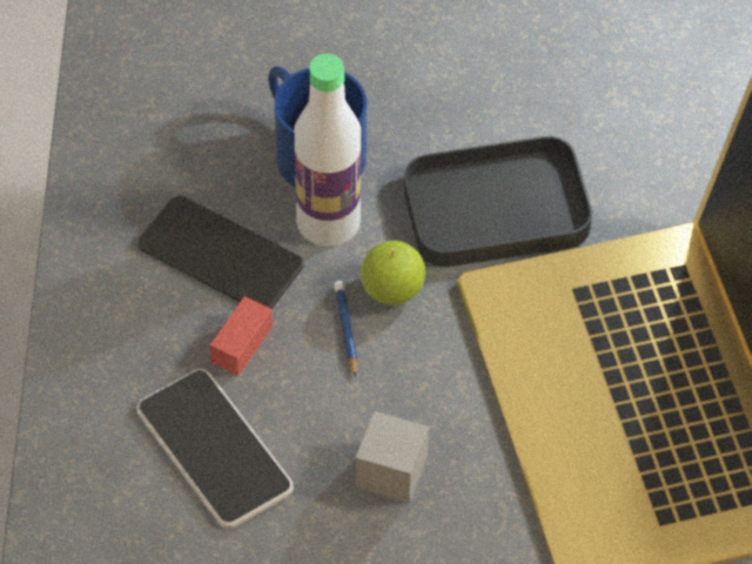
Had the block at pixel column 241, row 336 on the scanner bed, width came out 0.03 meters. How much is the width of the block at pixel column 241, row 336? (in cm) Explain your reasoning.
Real span = 3.0 cm (from the question)
So the width is 3.0 cm.
